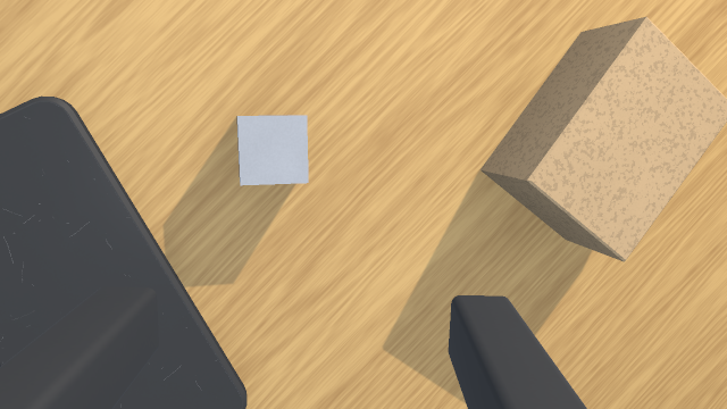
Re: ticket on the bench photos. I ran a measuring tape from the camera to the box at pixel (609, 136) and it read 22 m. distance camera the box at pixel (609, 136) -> I think there's been a mix-up: it looks like 21.5 cm, not 22 m.
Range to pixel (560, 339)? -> 27.4 cm
